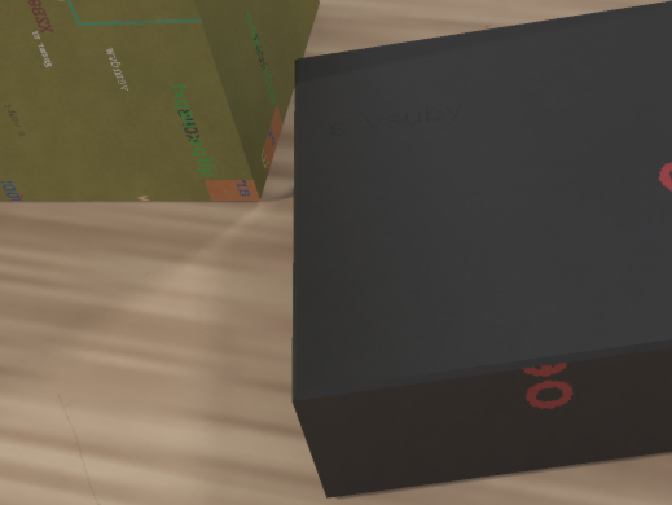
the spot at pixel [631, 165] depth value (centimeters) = 21.7
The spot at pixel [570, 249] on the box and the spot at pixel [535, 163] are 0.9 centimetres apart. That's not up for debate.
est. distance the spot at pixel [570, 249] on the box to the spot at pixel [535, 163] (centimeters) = 0.9
